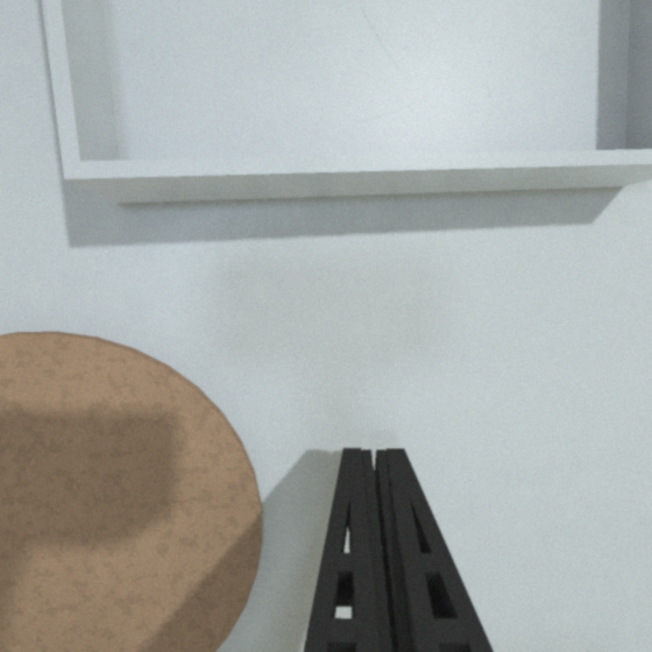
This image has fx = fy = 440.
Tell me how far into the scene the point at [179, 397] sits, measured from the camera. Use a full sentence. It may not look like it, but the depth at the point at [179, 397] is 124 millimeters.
The point at [179, 397] is at a depth of 124 millimeters.

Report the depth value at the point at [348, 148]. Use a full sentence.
The point at [348, 148] is at a depth of 124 millimeters.

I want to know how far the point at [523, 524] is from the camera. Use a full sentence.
The range from the camera to the point at [523, 524] is 151 millimeters.

